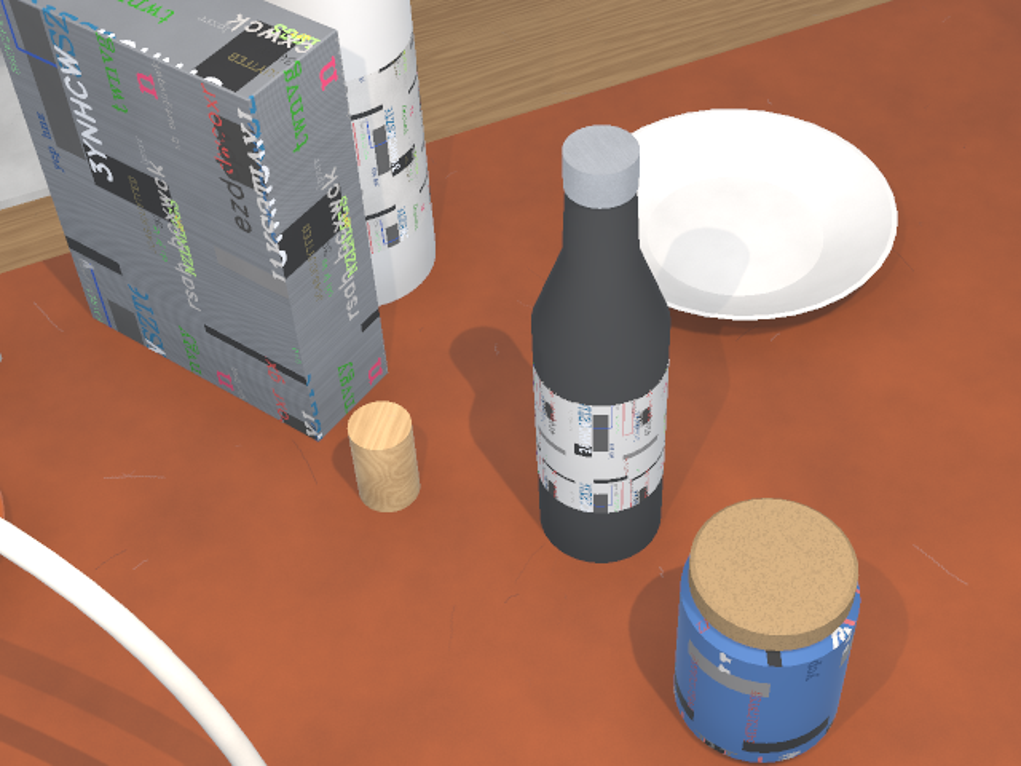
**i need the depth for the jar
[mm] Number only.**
603

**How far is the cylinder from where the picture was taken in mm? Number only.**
745

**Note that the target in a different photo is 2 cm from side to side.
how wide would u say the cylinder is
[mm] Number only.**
30

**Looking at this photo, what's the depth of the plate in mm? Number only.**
907

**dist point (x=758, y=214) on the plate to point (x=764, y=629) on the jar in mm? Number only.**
364

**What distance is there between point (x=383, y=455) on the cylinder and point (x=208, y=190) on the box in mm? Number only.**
149

